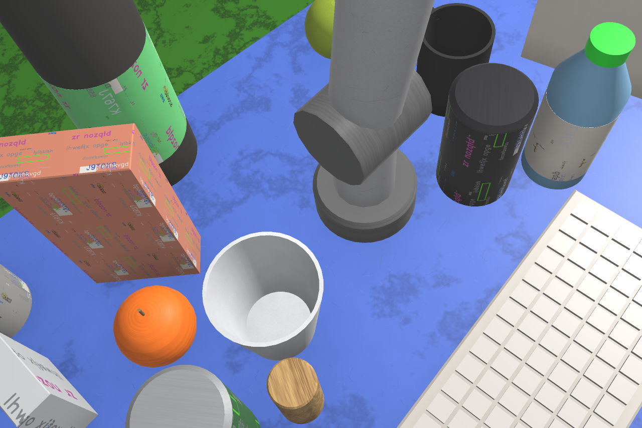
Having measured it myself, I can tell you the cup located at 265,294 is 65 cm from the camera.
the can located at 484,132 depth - 56 cm
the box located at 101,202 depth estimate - 52 cm
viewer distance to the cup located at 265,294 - 65 cm
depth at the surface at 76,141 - 50 cm
